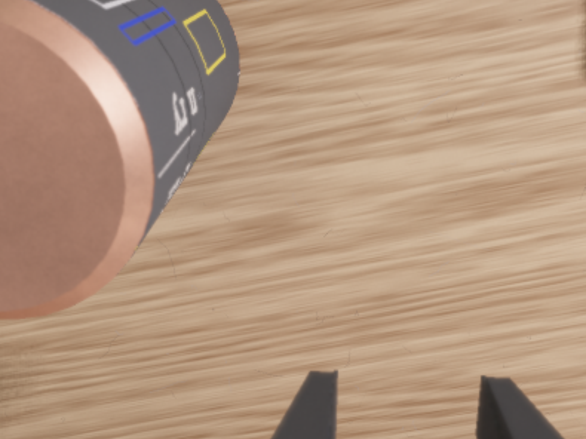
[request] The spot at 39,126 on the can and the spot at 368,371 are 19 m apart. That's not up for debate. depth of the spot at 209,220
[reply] Approximately 27.7 centimetres.
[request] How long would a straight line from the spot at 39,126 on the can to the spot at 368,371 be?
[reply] About 18.8 centimetres, going by the photo. Is 19 m a typo?
